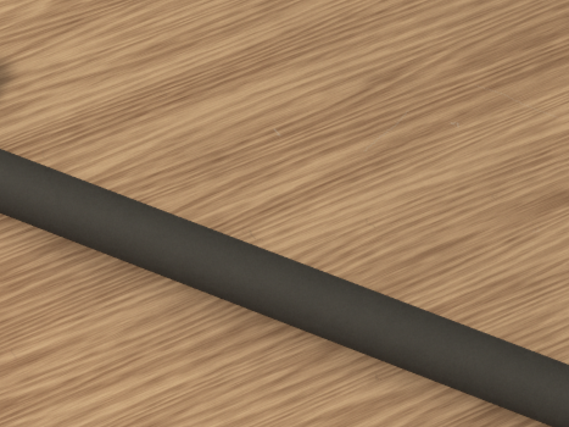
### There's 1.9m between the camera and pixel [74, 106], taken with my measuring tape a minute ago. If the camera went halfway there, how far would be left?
That comes to 0.95m.

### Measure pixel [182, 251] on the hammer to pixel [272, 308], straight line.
0.06m

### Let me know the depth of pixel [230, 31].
That's 1.95m.

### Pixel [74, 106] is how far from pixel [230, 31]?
Straight line: 0.11m.

